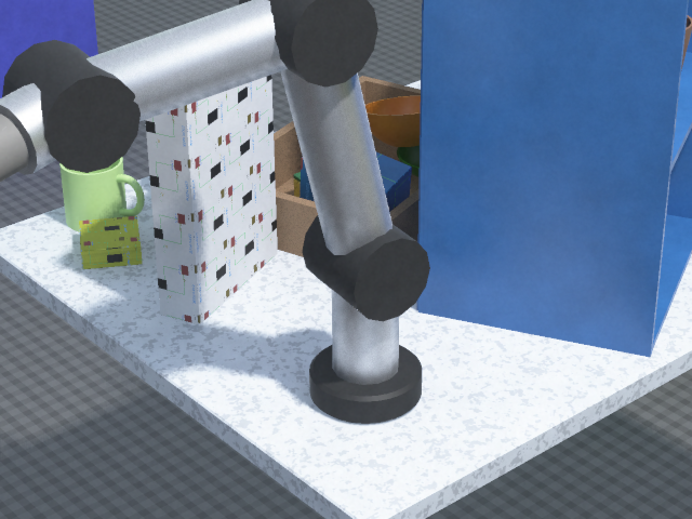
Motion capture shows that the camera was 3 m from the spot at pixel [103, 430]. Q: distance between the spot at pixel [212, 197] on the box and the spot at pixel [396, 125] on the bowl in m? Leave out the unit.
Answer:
0.39
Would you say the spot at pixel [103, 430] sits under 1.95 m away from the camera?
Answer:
No
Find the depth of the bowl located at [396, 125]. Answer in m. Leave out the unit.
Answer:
2.1
